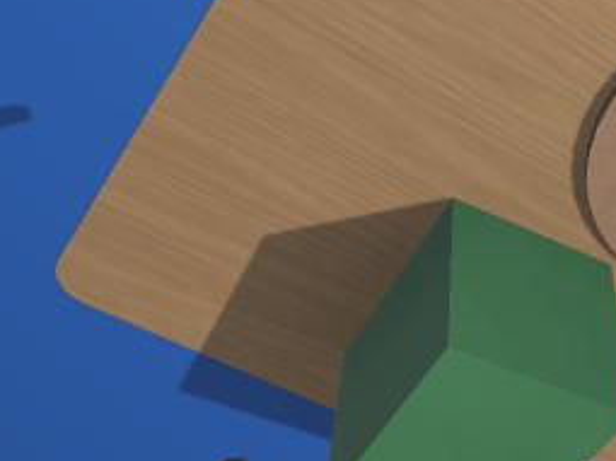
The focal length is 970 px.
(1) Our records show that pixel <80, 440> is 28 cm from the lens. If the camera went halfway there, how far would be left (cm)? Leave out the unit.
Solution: 14
